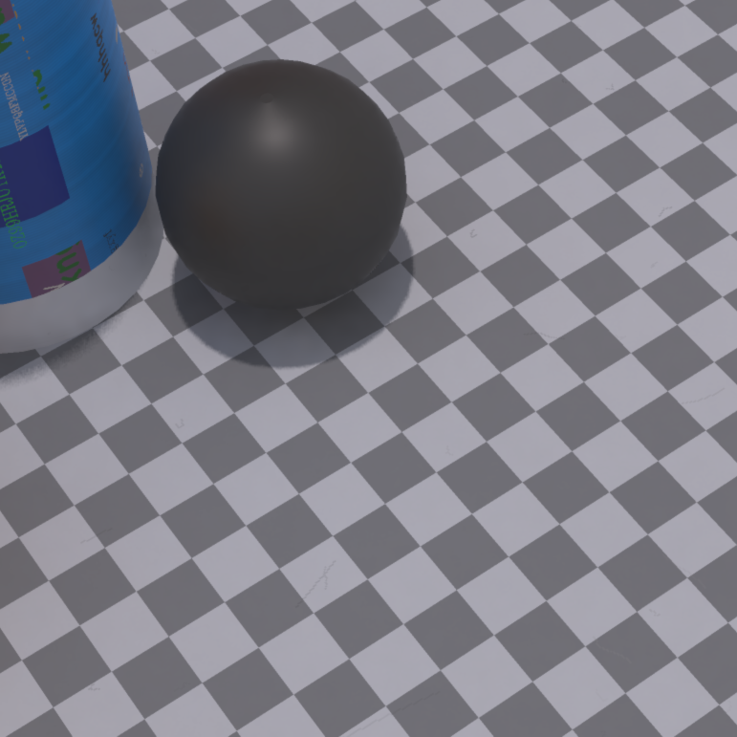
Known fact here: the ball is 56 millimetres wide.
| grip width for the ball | 56 millimetres |
